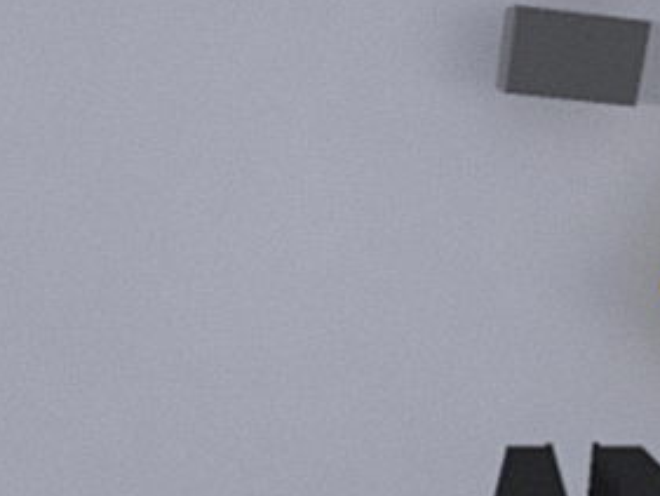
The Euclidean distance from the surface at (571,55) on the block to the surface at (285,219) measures 11.4 cm.
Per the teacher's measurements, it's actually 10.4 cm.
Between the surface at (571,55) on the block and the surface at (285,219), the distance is 10.4 cm.
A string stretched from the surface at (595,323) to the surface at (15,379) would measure 20.3 cm.
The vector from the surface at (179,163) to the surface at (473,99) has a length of 9.5 cm.
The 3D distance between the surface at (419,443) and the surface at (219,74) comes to 14.7 cm.
